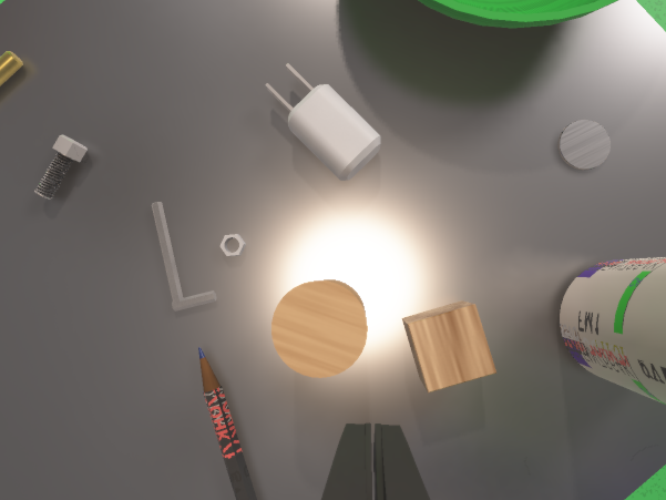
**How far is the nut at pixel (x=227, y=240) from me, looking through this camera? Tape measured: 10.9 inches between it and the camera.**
10.9 inches.

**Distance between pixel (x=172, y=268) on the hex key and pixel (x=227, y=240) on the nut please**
1.3 inches.

